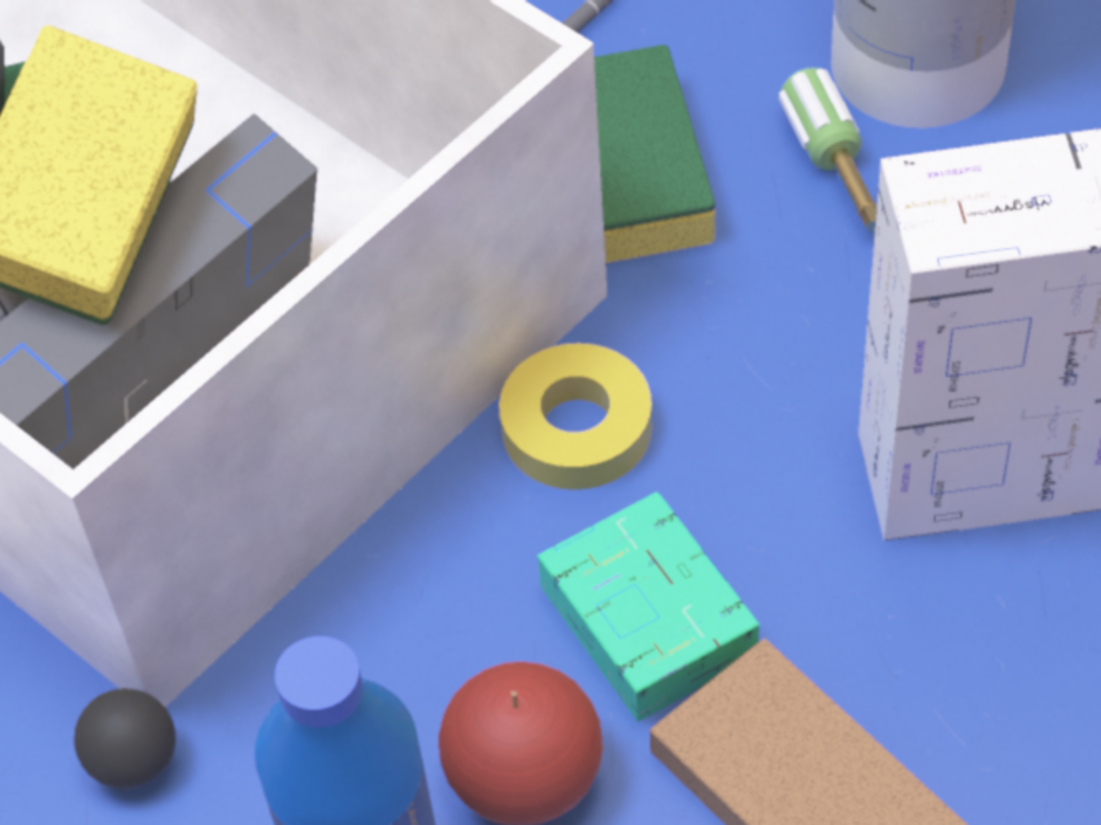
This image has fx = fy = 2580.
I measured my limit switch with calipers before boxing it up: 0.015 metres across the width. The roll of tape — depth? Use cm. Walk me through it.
Physical size ≈ 6.8 cm
Endpoints: (501, 417), (650, 417)
Apparent size = 650 − 501 = 149 px
Distance = focal length × physical size ÷ apparent size = 2580 × 6.8 ÷ 149 = 117.7 cm
